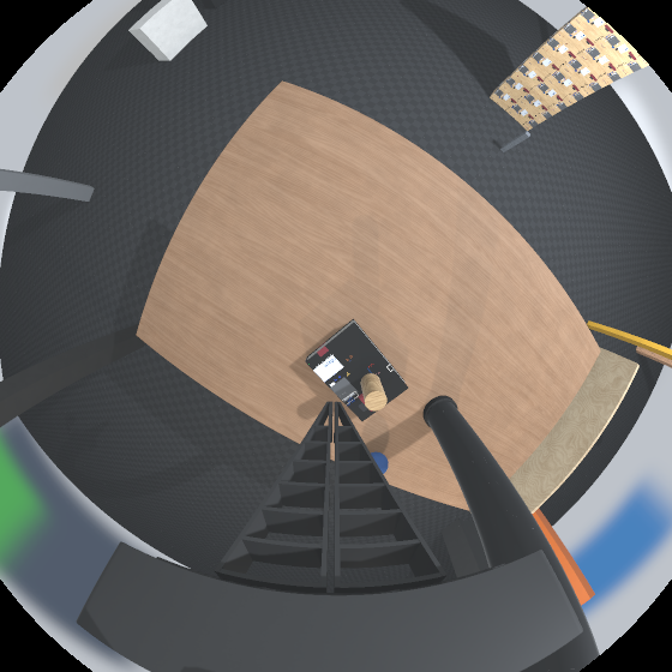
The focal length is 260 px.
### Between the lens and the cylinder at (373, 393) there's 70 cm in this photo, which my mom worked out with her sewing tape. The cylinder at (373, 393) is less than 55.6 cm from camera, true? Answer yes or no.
No.

